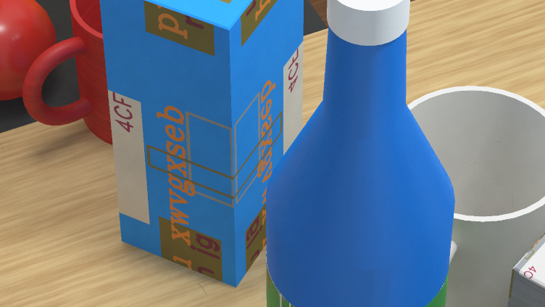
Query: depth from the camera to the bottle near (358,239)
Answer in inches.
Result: About 29.9 inches.
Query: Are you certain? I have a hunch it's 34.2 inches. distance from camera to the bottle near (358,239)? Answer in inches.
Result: About 29.9 inches from the camera.
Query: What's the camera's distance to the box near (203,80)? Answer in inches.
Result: Roughly 35.4 inches from the viewpoint.
